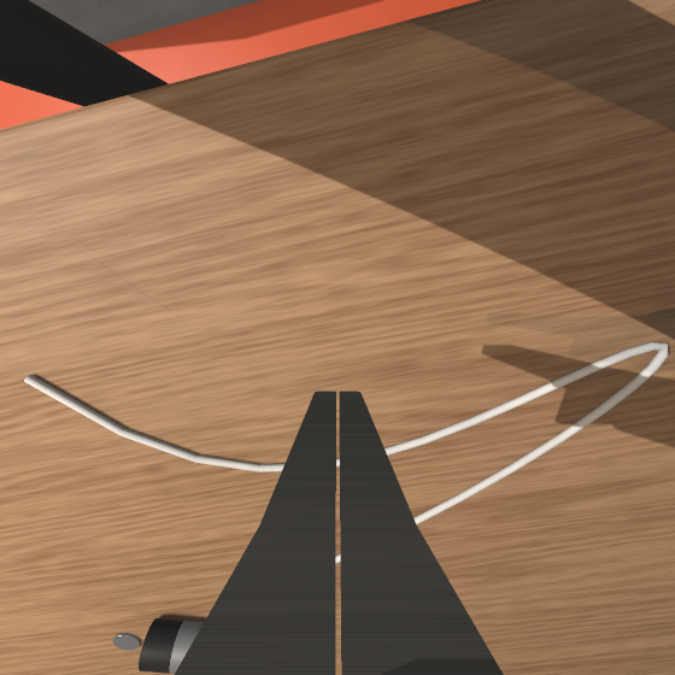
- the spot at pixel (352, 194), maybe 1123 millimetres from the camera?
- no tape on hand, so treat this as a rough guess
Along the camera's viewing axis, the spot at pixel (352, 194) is 177 millimetres out.
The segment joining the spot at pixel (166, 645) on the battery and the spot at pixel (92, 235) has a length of 310 millimetres.
